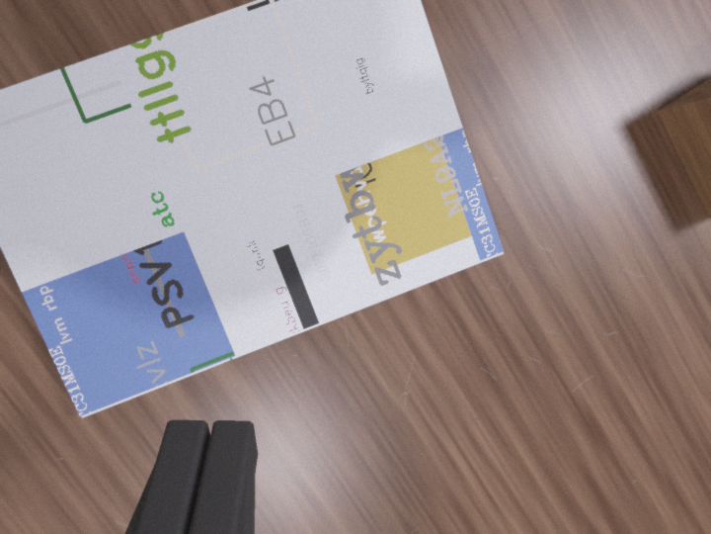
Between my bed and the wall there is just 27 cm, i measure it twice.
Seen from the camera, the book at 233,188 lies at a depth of 21 cm.
